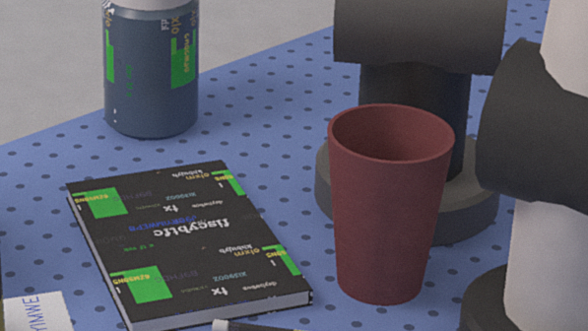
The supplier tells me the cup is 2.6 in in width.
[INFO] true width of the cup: 2.6 in
